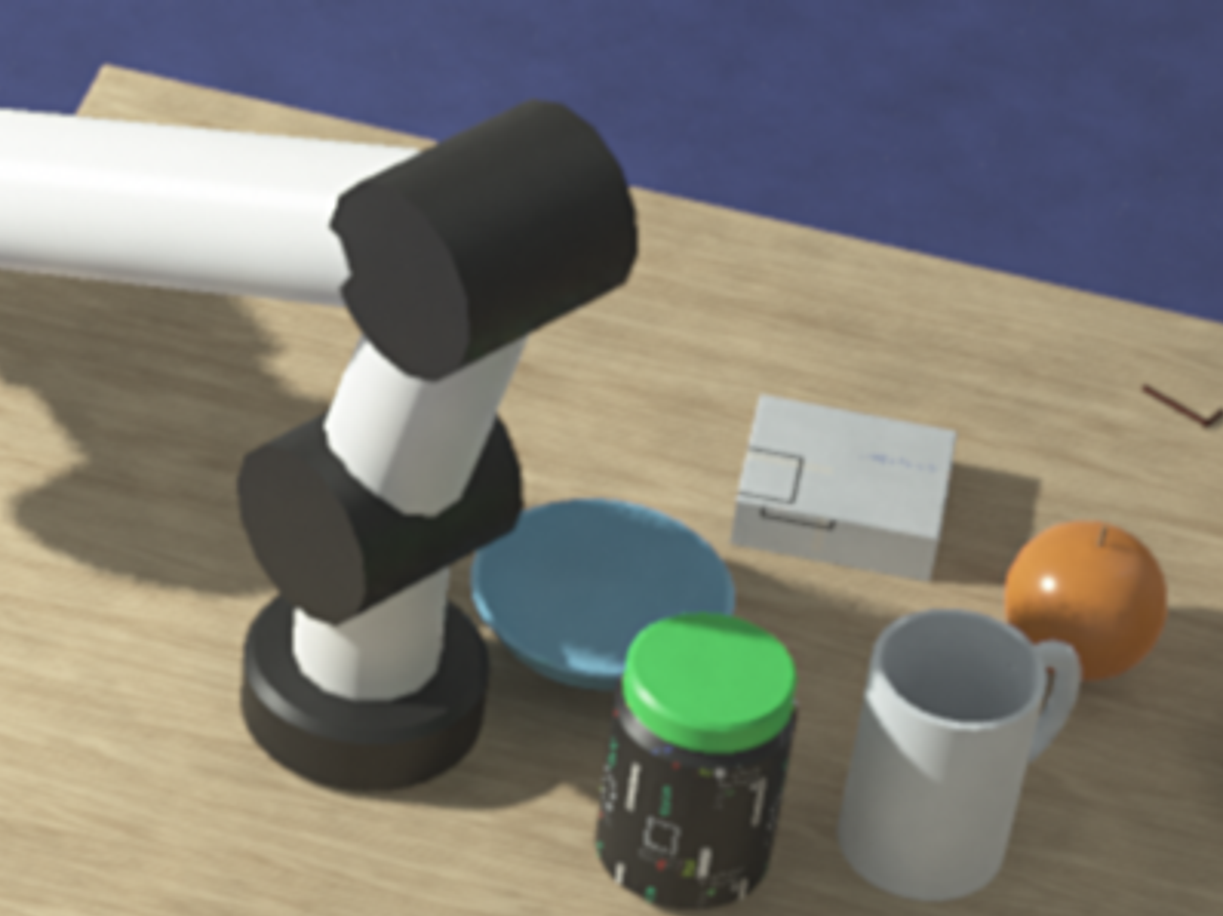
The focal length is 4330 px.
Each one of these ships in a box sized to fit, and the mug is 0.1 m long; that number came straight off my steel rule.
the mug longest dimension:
0.1 m
